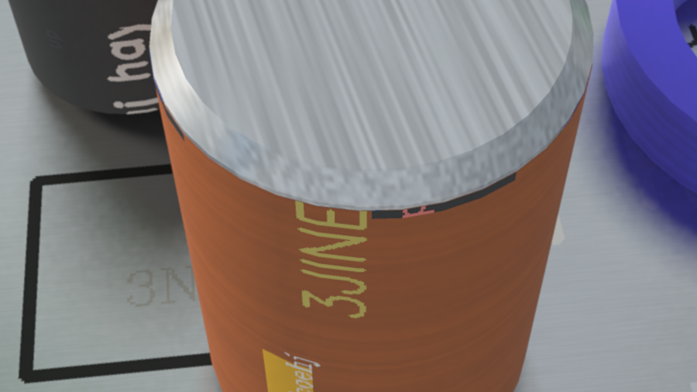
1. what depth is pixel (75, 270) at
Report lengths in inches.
11.9
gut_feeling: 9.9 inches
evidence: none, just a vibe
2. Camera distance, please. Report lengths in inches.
11.9
